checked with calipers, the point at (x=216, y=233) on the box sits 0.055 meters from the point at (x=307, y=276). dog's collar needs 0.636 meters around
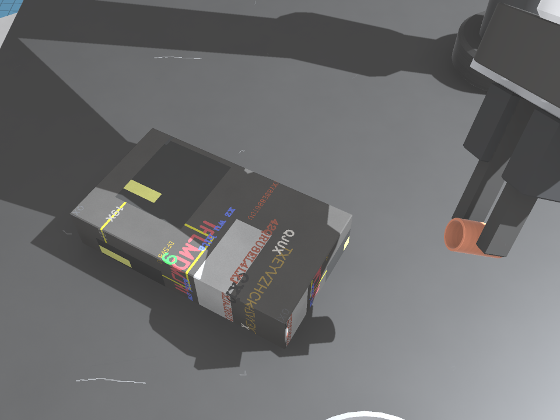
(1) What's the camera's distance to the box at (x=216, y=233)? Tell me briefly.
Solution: It's 0.329 meters away.
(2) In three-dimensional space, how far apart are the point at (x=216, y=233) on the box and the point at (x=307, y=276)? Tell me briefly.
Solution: It's 0.055 meters, as stated.
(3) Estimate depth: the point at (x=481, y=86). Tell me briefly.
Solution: The depth is 0.436 meters.
